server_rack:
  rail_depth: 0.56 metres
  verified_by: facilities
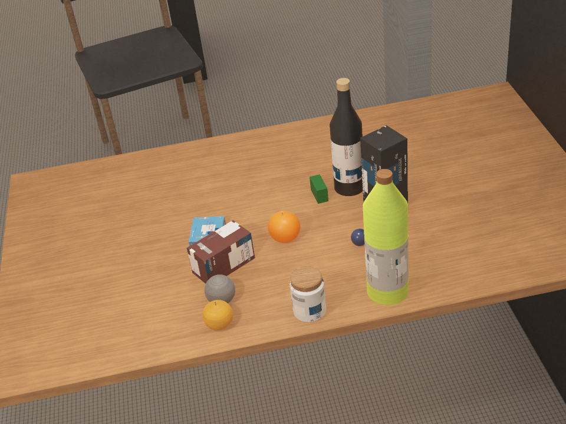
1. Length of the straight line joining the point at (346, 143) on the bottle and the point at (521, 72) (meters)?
0.64
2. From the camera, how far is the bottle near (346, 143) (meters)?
1.97
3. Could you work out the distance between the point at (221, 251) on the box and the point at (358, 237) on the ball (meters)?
0.31
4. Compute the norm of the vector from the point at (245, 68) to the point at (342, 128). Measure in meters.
2.31
